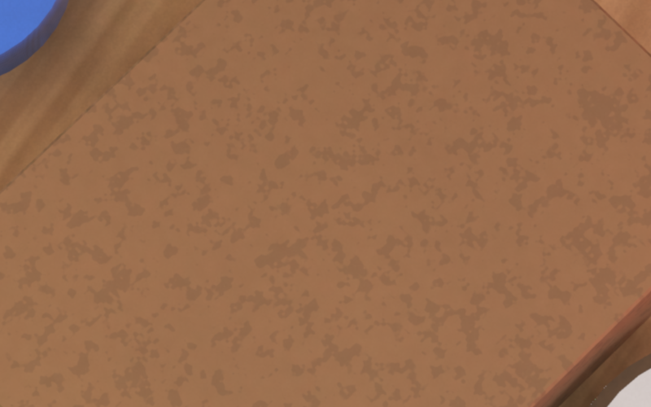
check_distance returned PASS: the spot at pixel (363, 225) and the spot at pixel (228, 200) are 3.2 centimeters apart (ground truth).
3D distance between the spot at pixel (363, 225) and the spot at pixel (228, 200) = 3.2 centimeters.
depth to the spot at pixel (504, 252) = 97.9 centimeters.
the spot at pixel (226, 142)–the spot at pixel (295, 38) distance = 3 centimeters.
